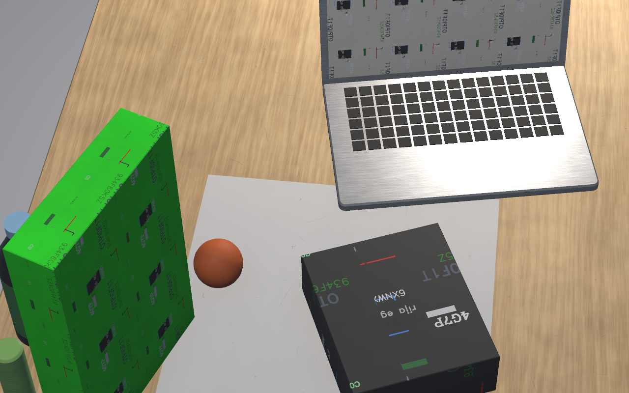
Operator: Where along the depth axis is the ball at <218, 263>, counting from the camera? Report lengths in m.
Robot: About 1.64 m.
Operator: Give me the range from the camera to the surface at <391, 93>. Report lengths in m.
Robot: That's 1.87 m.
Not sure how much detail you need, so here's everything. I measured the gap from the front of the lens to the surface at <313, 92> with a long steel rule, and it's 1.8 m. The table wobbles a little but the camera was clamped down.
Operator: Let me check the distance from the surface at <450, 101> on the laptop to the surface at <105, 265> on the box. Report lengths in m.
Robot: I get 0.59 m.
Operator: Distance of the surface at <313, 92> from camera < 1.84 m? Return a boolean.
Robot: true
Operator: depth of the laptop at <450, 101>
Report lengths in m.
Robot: 1.77 m from the camera.
